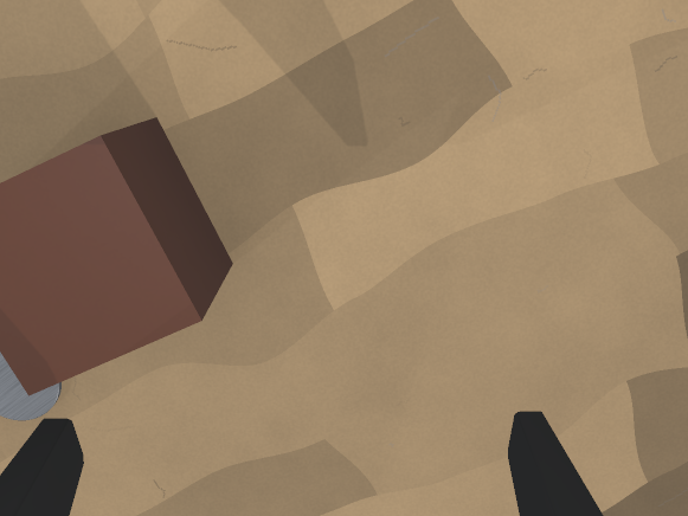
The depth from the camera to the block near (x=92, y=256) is 13.4 cm.
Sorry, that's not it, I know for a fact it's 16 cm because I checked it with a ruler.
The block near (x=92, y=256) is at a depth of 16 cm.
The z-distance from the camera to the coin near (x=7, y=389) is 21.9 cm.
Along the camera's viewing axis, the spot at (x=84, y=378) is 22 cm out.
